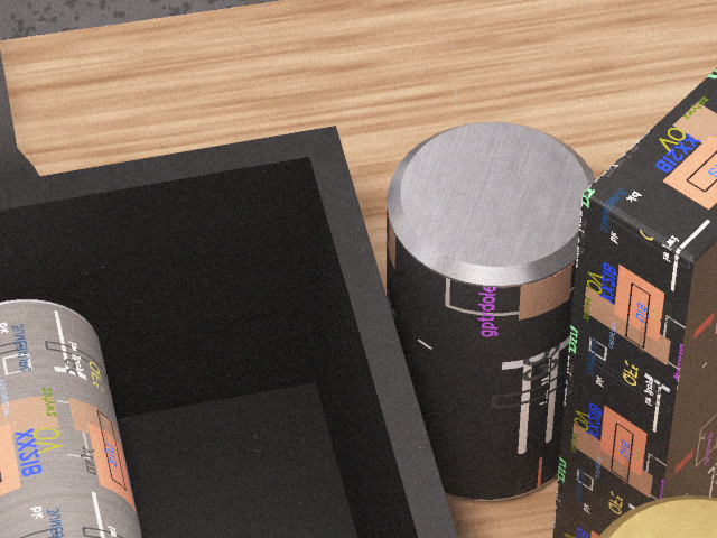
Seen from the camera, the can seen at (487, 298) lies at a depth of 86cm.
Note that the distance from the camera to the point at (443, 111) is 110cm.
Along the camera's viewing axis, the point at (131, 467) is 99cm out.
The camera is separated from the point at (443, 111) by 110cm.
